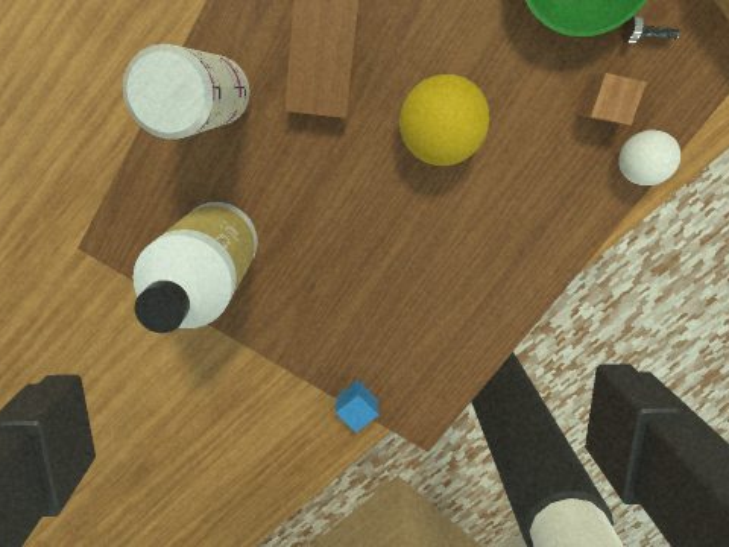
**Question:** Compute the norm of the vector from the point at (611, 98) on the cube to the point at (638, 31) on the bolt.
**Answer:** about 52 mm

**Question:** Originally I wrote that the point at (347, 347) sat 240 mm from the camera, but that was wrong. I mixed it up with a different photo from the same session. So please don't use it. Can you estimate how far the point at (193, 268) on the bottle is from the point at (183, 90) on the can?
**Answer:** about 109 mm

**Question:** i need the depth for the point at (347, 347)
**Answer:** about 522 mm

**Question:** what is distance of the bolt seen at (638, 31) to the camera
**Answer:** about 424 mm

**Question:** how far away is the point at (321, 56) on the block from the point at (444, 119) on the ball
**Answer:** about 106 mm

